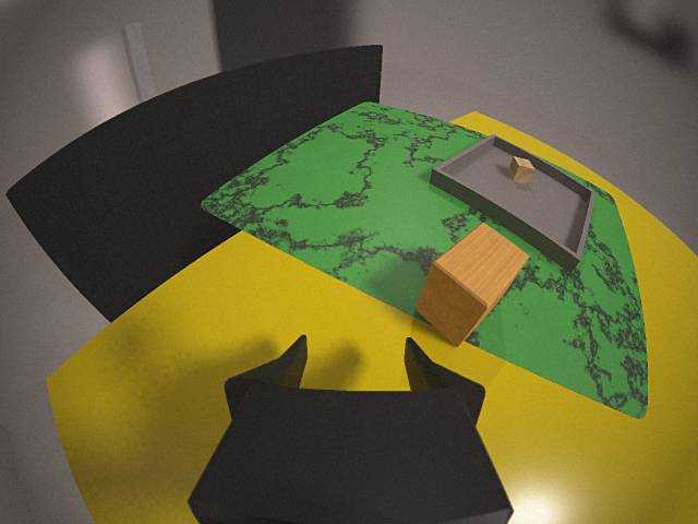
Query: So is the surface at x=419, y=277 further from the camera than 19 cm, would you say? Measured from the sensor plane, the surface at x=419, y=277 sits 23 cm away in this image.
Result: Yes
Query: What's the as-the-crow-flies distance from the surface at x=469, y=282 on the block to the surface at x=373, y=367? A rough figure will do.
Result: 8 cm
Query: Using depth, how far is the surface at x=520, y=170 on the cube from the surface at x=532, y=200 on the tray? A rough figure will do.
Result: 4 cm
